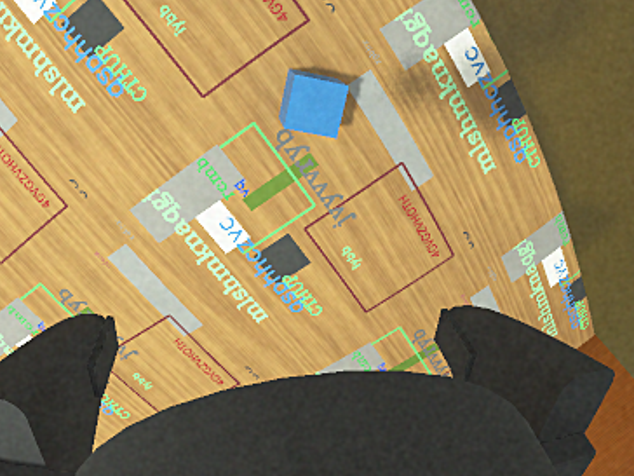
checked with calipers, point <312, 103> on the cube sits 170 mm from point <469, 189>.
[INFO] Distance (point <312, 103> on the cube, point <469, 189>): 170 mm
